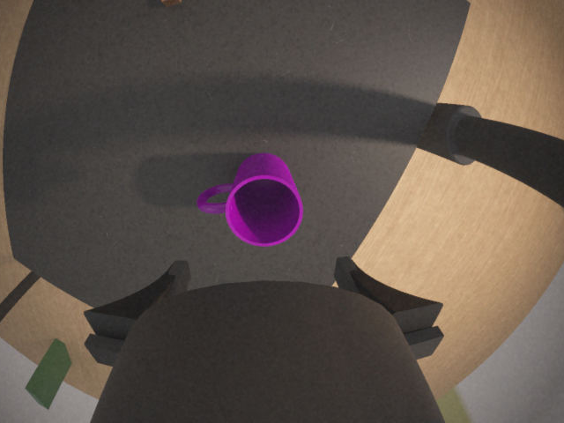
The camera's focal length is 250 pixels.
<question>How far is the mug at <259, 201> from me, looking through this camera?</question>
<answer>31.7 cm</answer>
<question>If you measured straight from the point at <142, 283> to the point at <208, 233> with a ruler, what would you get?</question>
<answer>16.6 cm</answer>
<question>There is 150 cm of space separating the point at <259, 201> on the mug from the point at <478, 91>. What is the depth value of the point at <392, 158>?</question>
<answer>29.7 cm</answer>
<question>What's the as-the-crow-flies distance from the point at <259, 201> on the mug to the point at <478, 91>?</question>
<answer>150 cm</answer>
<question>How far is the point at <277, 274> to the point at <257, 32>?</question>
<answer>31.9 cm</answer>
